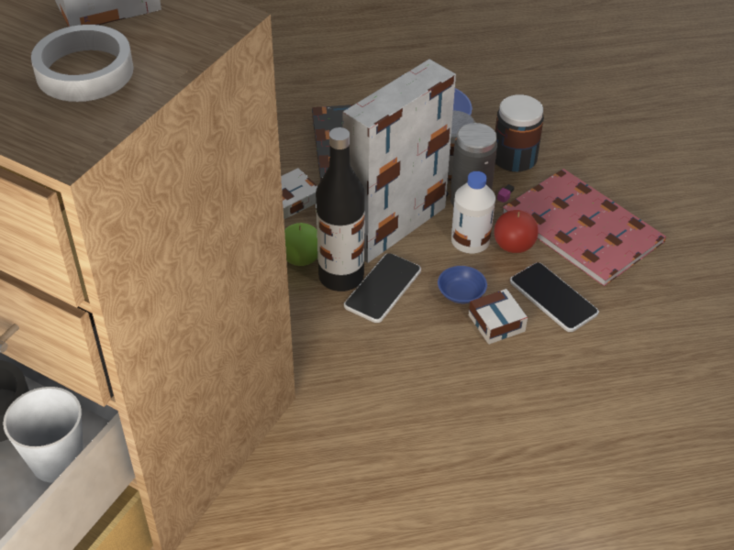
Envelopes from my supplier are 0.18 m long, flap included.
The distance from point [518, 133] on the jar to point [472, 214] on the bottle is 0.23 m.
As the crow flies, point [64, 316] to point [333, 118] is 1.05 m.
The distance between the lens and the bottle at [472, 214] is 1.8 m.
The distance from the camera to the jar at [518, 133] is 1.94 m.
